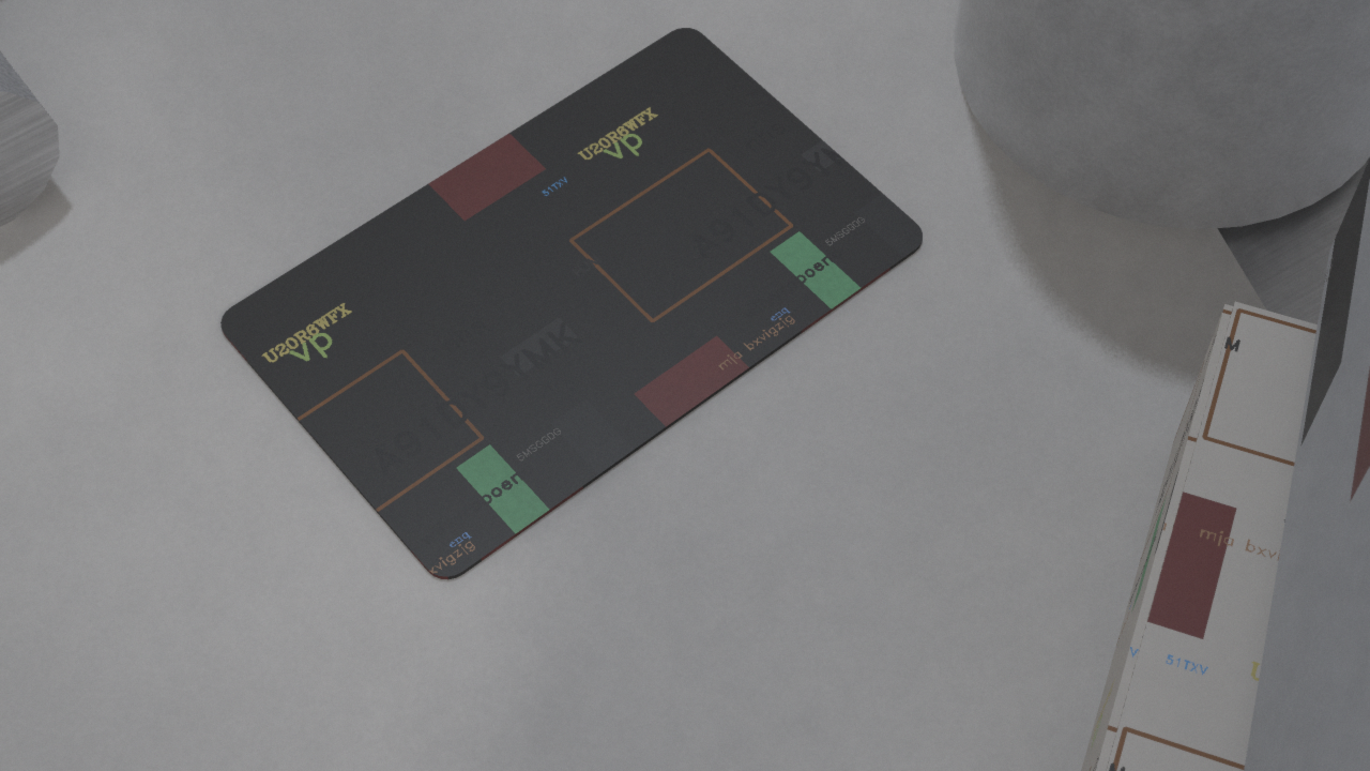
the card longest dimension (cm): 8.6
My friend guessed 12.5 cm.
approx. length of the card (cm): 8.6
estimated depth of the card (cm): 28.3
